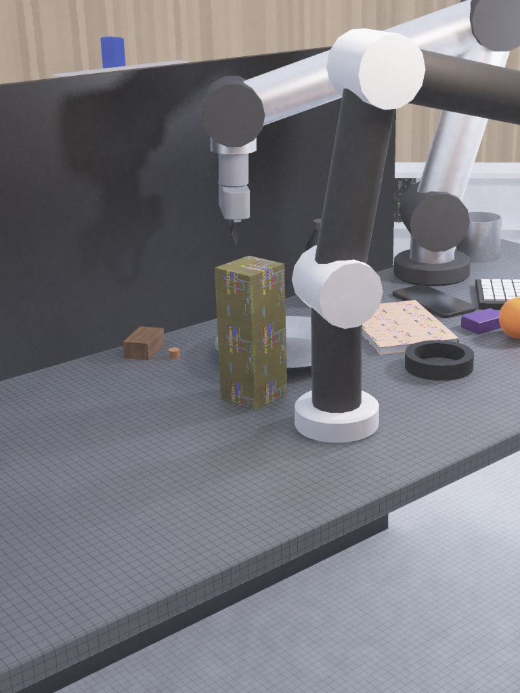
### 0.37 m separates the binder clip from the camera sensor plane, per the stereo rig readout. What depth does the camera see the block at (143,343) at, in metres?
1.6 m

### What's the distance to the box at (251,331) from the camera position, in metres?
1.38 m

